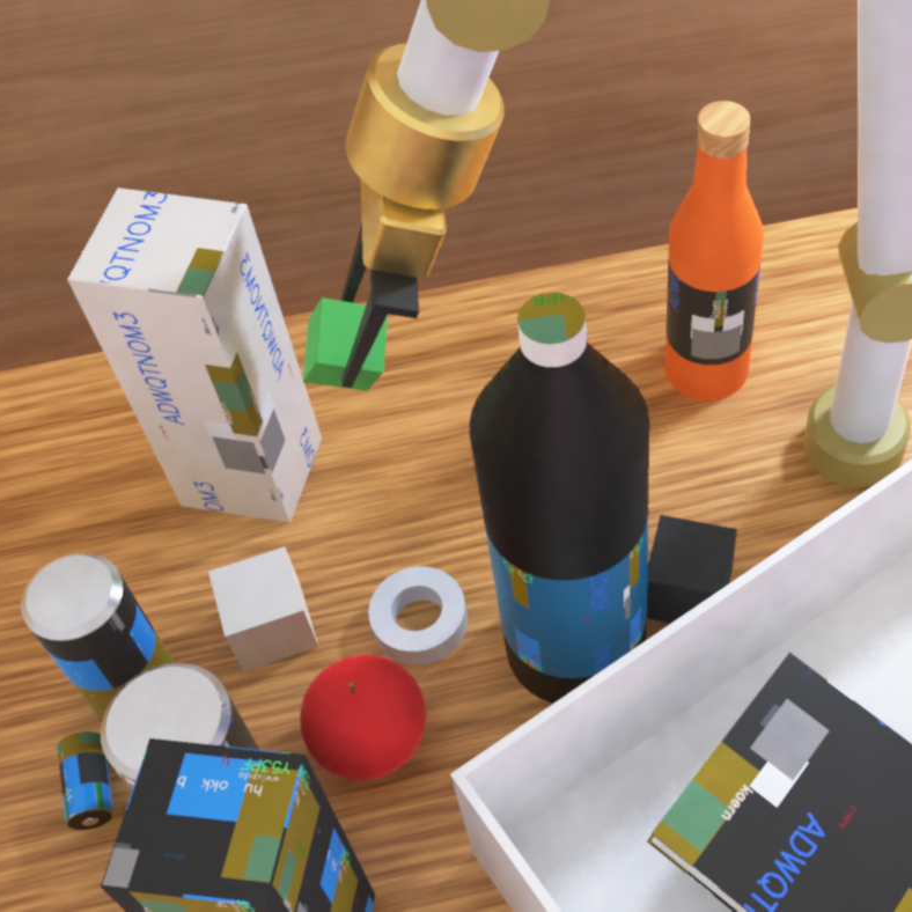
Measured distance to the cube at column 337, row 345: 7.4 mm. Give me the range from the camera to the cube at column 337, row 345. It looks closer to 764 mm, so I'd double-check that 7.4 mm.
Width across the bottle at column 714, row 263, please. about 57 mm
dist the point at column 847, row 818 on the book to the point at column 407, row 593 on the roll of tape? about 314 mm
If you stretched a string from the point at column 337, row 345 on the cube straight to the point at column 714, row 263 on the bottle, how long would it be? about 240 mm
